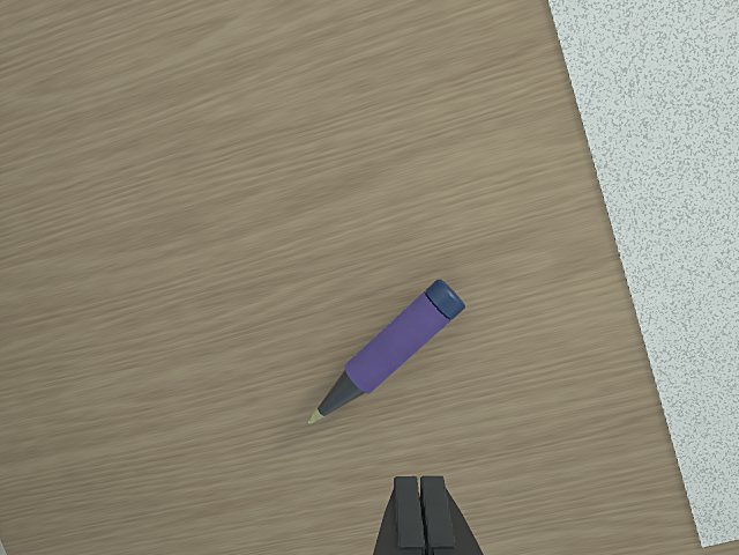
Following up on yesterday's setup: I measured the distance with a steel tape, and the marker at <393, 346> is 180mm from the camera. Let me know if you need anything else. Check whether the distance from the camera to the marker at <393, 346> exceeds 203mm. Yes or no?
No
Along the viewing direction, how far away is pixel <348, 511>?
209mm.
